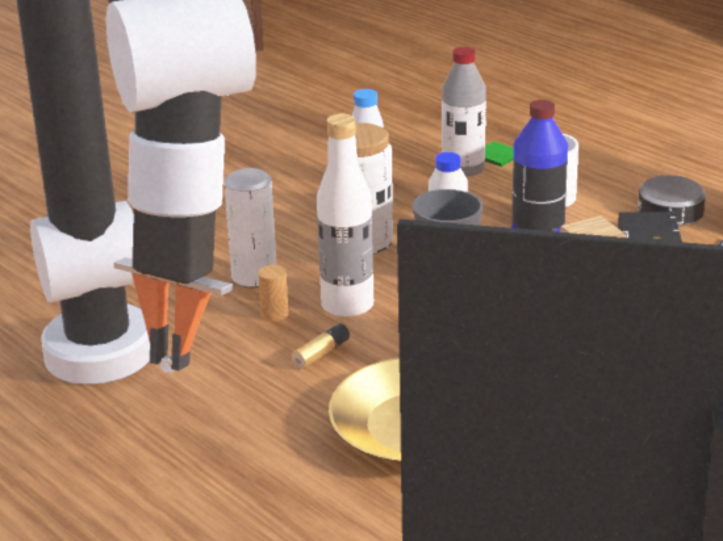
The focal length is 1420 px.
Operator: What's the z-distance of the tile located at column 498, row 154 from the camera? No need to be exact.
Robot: 78 in
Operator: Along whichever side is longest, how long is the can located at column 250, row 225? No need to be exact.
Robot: 5 in
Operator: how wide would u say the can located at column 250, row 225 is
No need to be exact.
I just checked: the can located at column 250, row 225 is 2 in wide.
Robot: 2 in
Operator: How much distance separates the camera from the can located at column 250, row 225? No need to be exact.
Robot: 60 in
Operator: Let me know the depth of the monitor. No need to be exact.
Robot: 38 in
